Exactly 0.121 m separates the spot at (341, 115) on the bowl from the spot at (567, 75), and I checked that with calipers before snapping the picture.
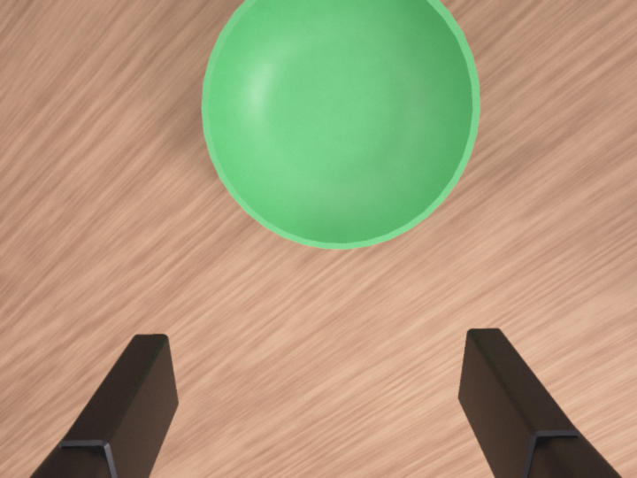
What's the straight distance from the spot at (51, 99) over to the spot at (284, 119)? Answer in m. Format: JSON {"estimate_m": 0.136}
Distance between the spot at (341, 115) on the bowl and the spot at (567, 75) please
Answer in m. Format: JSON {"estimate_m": 0.121}
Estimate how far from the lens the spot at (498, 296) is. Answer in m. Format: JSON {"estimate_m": 0.269}
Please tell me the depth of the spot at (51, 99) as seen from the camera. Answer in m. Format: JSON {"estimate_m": 0.242}
